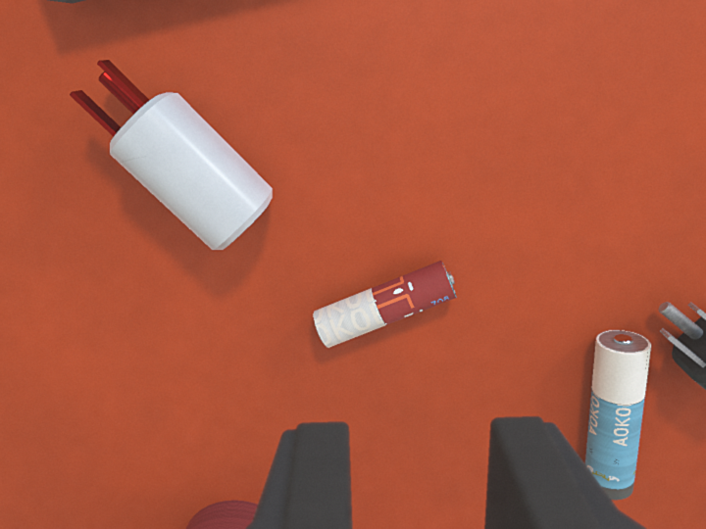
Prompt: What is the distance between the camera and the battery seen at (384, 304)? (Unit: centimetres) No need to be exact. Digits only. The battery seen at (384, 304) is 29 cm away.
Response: 29

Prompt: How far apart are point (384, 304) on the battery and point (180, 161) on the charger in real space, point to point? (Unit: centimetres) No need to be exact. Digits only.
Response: 12

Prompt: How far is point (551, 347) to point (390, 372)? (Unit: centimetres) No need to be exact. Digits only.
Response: 9

